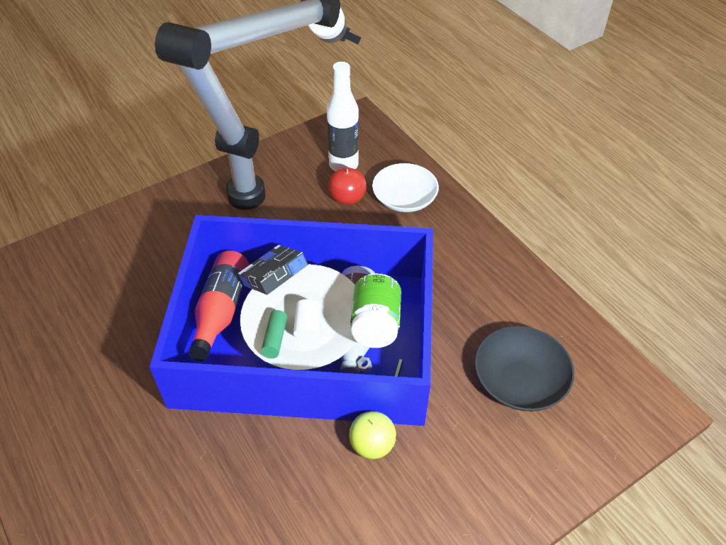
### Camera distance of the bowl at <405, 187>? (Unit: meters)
roughly 1.441 m

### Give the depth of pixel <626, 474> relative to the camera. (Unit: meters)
roughly 1.07 m

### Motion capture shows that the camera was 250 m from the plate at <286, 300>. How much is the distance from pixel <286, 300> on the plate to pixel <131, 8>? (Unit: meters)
roughly 2.478 m

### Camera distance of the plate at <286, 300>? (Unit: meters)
About 1.194 m, going by the photo. Is 250 m a typo?

